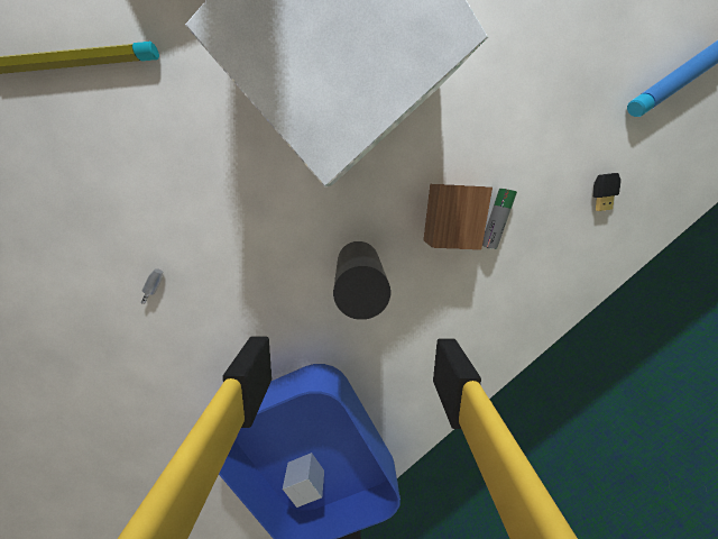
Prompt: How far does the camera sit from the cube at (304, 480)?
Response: 29.7 centimetres

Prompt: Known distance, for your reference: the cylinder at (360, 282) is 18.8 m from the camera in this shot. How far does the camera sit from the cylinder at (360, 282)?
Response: About 18.8 centimetres, going by the photo. Is 18.8 m a typo?

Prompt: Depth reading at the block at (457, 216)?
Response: 22.8 centimetres

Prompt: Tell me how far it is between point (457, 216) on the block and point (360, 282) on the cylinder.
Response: 9.9 centimetres

